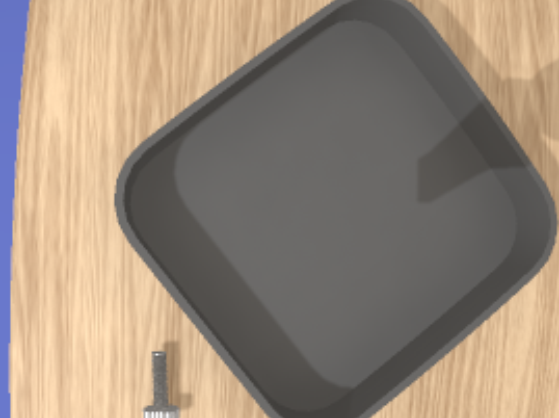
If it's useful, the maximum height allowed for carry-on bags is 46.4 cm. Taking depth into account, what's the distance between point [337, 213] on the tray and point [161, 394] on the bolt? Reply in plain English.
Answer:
Straight-line distance, point [337, 213] on the tray to point [161, 394] on the bolt: 13.2 cm.
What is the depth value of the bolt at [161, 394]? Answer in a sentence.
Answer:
Relative to the camera, the bolt at [161, 394] sits at a depth of 33.1 cm.
